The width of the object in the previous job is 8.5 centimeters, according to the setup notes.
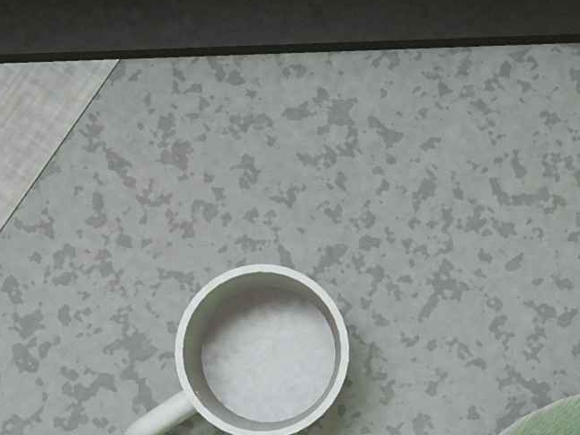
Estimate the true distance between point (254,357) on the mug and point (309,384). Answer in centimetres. 3 centimeters
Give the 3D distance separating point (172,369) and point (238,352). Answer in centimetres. 3.4 centimeters
